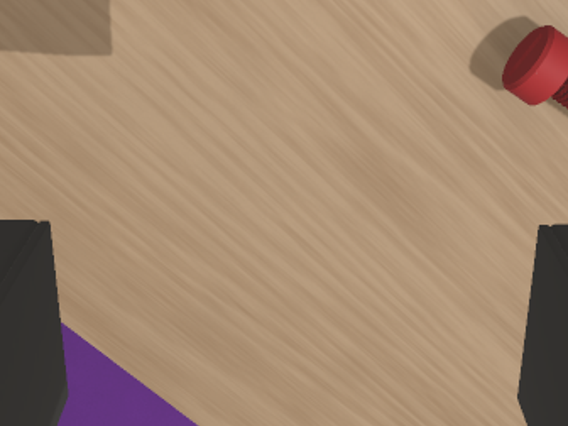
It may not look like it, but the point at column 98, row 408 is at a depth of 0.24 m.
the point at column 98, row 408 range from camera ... 0.24 m
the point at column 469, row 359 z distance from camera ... 0.23 m
